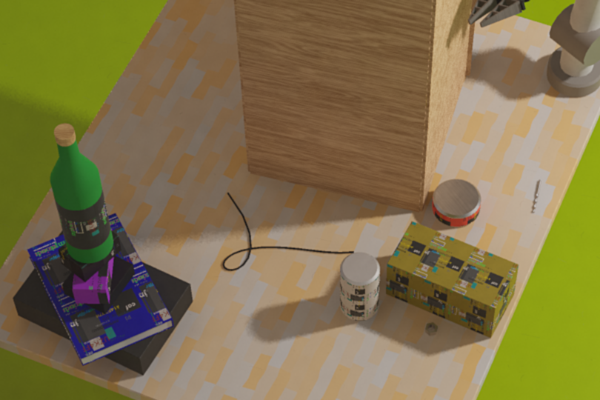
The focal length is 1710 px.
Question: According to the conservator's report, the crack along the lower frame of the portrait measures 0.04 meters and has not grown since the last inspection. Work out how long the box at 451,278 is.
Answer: 0.21 meters or so.

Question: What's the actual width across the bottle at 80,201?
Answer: 0.07 meters, roughly.

